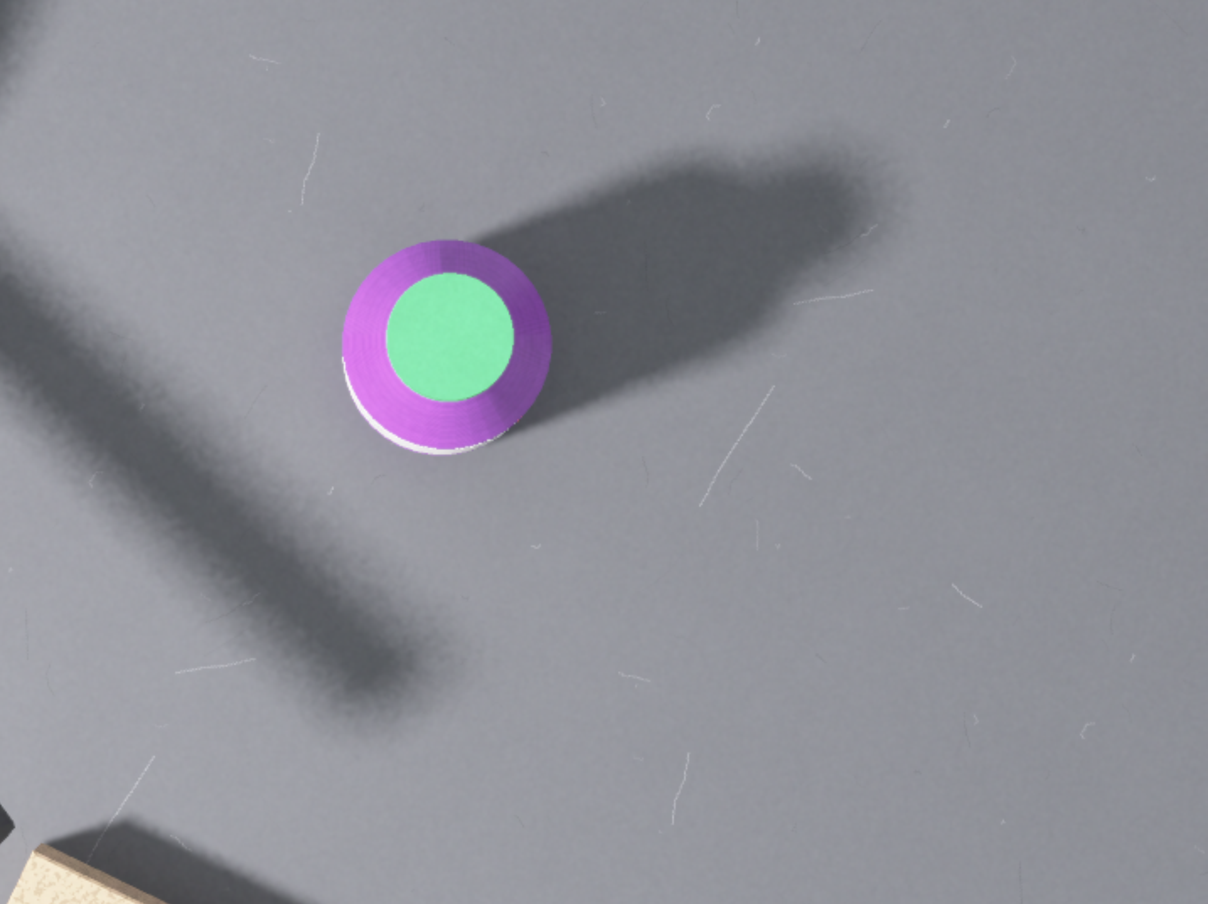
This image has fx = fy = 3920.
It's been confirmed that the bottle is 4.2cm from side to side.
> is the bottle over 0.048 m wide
No
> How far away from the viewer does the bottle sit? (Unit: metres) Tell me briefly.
The camera is 0.773 m from the bottle.
